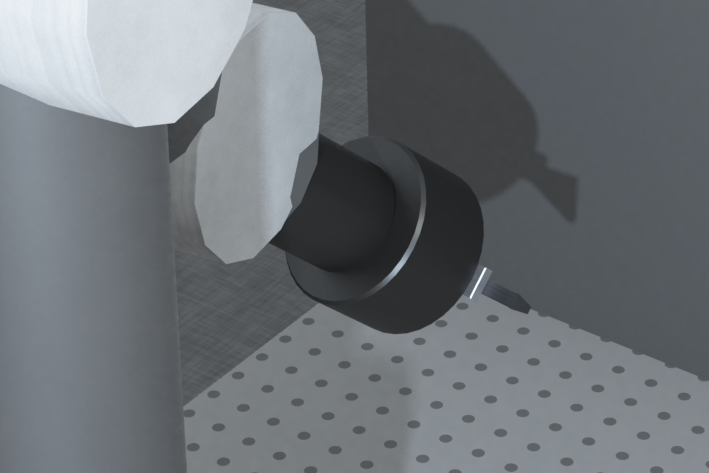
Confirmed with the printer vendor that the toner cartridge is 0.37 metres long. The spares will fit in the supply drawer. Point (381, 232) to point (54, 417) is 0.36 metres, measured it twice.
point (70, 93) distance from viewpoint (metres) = 0.811
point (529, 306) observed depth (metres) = 1.311
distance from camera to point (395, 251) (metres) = 1.238
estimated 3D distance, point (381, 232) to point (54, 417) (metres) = 0.36
